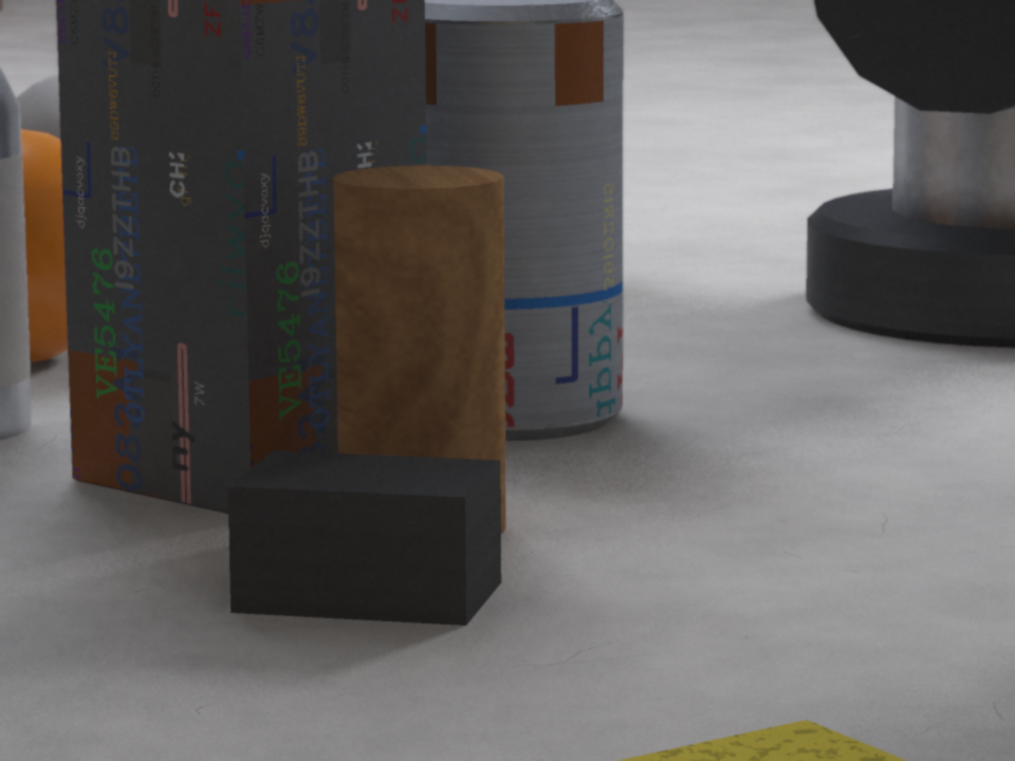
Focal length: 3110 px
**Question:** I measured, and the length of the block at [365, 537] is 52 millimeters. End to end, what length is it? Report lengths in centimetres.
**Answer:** 5.2

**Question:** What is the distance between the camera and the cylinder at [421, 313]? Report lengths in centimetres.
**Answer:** 60.7

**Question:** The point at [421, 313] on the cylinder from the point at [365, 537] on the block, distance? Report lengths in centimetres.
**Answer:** 6.1

